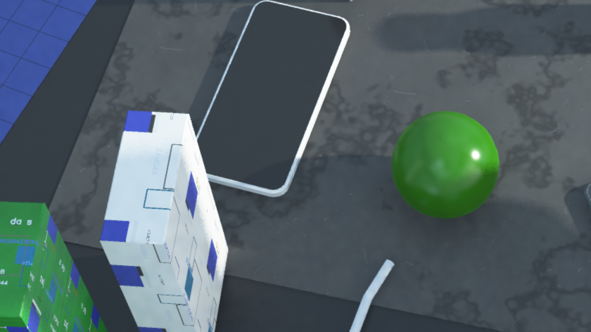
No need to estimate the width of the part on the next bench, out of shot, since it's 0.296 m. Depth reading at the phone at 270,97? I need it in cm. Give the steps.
Actual size ≈ 7.7 cm
Opposite edges: (221, 78), (316, 115)
Size in the image = √((316 - 221)² + (115 - 78)²) = 102 px
Focal length ≈ 1520 px
Depth = focal length · actual size / size in the image = 1520 · 7.7 / 102 = 114.7 cm
